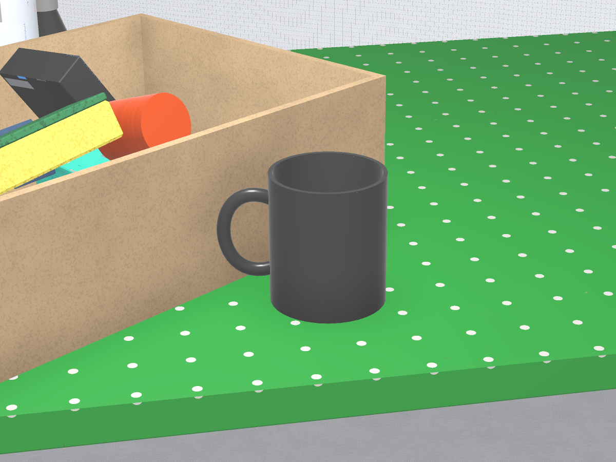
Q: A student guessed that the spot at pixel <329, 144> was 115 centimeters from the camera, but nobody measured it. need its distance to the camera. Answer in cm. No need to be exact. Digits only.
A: 101
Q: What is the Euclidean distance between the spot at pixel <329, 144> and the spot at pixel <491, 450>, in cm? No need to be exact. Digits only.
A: 158
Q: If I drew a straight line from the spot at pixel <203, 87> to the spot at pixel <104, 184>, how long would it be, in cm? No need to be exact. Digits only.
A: 34
